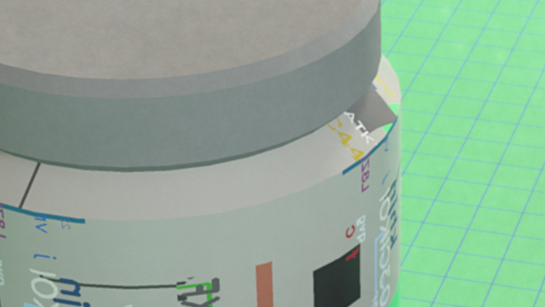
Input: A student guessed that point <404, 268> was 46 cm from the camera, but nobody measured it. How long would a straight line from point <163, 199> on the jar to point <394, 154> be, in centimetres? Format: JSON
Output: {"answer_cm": 4.5}
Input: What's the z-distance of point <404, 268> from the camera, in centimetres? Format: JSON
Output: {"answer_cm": 40.7}
